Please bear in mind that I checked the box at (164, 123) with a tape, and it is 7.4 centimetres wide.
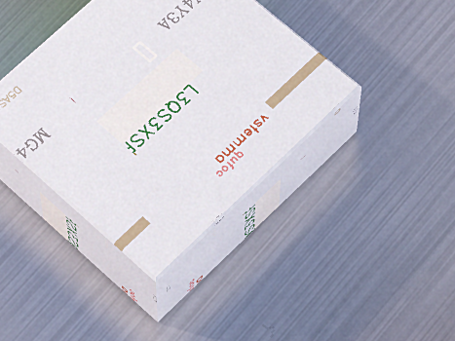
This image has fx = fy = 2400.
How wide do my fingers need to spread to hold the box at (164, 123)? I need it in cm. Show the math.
Actual size = 7.4 cm (as stated)
Answer: 7.4 cm
